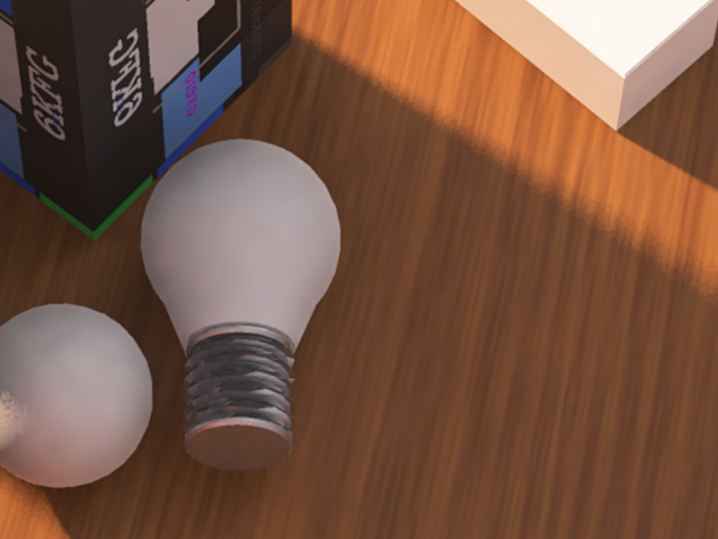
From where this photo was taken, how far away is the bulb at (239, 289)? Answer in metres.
It's roughly 0.763 m from the lens.
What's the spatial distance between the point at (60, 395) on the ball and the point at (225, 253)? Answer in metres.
The distance is about 0.052 m.
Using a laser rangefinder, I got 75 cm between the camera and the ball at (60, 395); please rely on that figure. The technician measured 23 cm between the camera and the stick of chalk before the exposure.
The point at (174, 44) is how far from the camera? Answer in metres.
It's 0.786 m away.
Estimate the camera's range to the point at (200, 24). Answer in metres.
The depth is 0.791 m.
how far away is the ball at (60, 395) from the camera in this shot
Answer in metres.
No need to estimate: it's 0.75 m.
